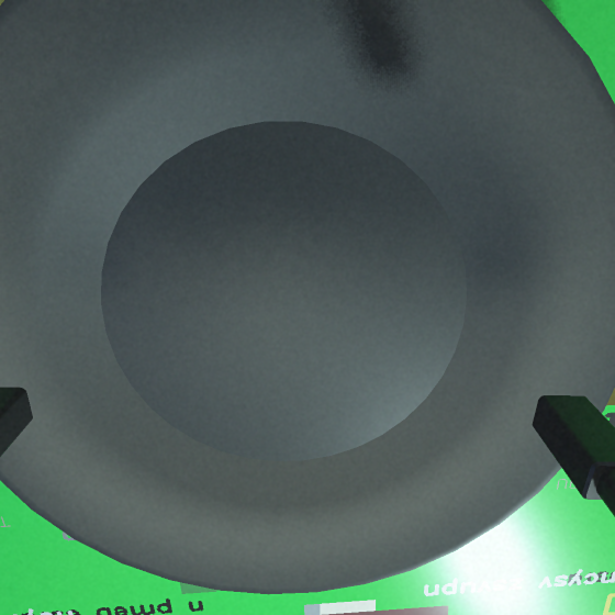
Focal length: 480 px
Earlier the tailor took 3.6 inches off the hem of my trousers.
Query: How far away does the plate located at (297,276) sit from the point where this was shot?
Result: Around 6 inches.
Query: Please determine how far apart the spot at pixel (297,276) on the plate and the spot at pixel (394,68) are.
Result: About 2.5 inches.
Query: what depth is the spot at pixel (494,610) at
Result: Around 8.6 inches.
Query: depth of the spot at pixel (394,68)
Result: That's 4.9 inches.
